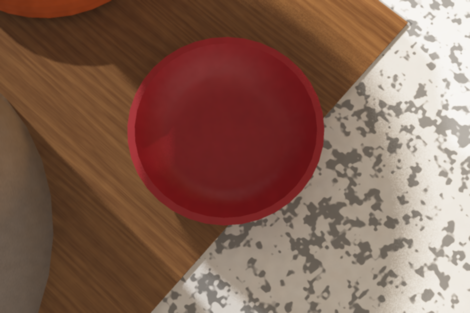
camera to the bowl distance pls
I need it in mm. roughly 254 millimeters
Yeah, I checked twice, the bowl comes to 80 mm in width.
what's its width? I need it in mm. 80 millimeters
